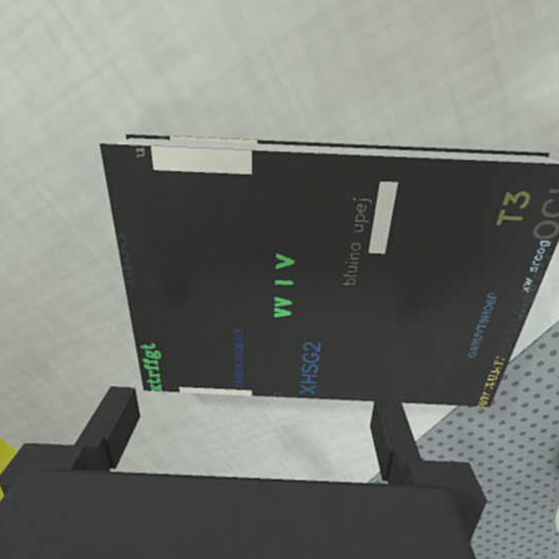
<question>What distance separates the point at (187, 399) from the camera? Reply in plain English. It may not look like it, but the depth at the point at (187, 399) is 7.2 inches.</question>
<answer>The camera is 7.2 inches from the point at (187, 399).</answer>
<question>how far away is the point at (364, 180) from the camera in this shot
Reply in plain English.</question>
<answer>That's 4.4 inches.</answer>
